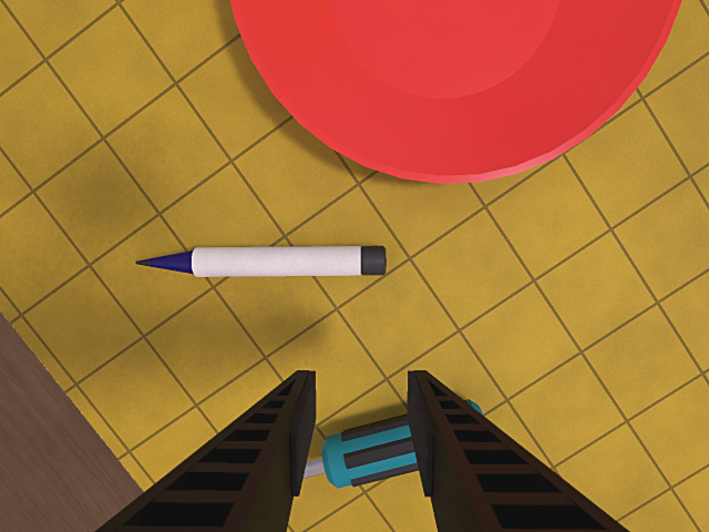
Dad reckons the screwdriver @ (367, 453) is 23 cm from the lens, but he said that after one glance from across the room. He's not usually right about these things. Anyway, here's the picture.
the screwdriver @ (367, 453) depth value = 17.7 cm
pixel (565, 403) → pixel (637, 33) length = 15.8 cm
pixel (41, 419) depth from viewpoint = 103.2 cm
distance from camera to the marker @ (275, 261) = 17.8 cm
